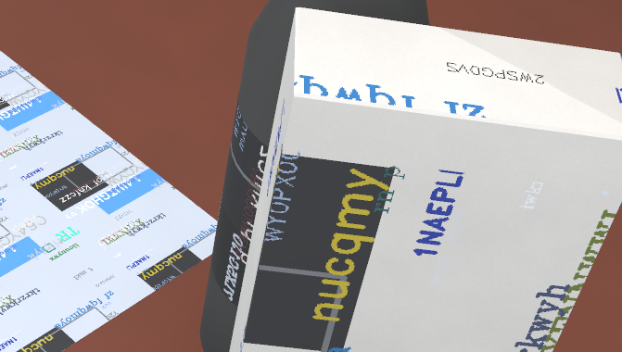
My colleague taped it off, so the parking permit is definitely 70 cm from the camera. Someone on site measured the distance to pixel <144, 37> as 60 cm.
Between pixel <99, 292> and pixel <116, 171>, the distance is 7 cm.
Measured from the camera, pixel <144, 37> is 60 cm away.
